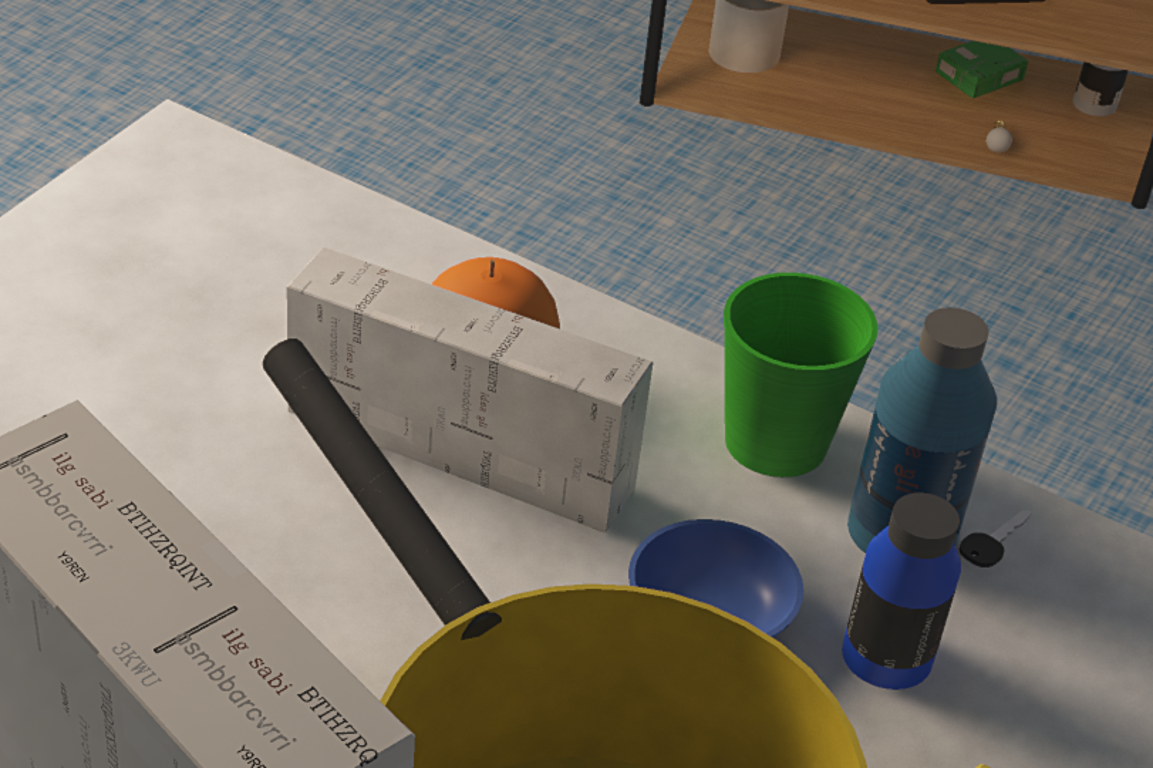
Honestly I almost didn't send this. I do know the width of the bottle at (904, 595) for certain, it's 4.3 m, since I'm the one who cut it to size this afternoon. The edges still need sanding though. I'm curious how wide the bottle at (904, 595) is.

Roughly 4.3 cm. The 4.3 m figure must have the wrong number or unit.

